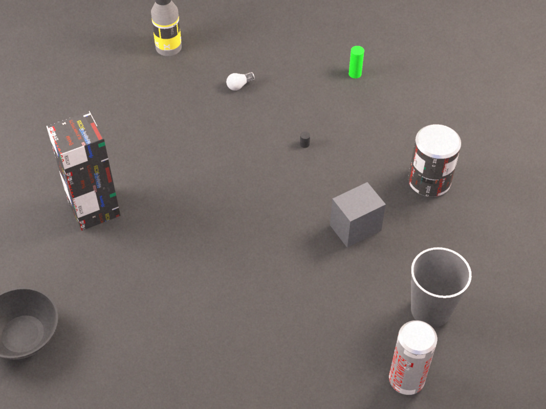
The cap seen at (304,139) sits 1.64 metres from the camera.
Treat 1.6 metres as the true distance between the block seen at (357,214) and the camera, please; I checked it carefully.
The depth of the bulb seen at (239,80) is 1.86 metres.
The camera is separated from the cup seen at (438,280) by 1.56 metres.
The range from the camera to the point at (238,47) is 1.96 metres.
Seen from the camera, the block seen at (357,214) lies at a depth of 1.6 metres.
